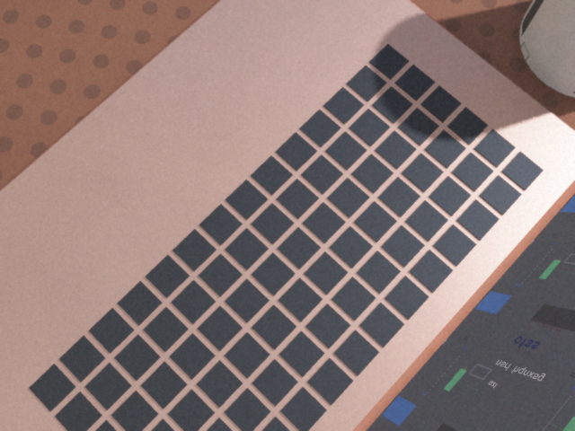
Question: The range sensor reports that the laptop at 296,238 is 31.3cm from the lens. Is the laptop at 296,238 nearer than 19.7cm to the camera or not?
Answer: No.

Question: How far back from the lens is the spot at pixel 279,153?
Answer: The distance between the lens and the spot at pixel 279,153 is 32.5cm.

